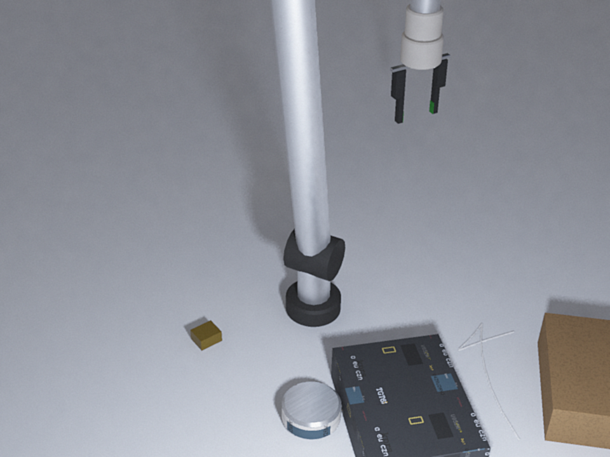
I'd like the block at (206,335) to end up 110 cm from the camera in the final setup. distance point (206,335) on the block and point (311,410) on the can roughly 23.2 cm
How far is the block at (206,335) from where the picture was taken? About 135.6 cm from the camera.
